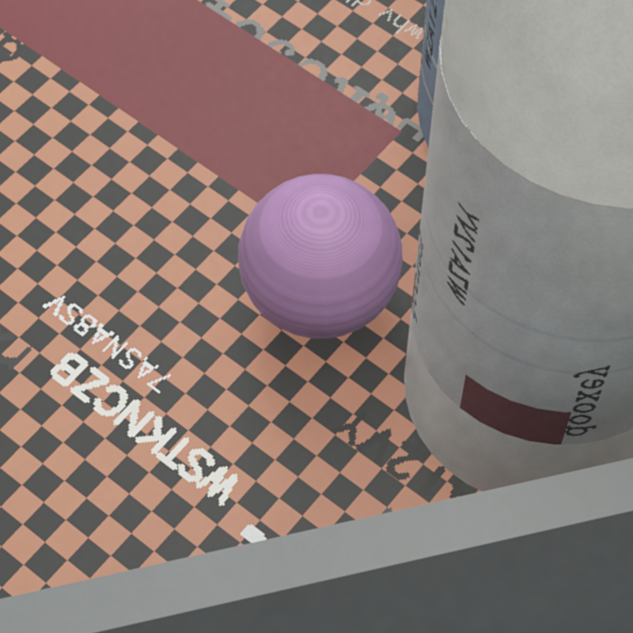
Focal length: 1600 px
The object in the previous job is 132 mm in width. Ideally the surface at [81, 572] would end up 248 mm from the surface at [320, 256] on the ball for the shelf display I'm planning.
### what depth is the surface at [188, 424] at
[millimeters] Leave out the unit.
458

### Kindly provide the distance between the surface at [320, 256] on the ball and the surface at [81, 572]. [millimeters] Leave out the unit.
108

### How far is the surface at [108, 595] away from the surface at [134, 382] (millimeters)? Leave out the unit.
161

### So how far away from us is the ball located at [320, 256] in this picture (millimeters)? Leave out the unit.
435

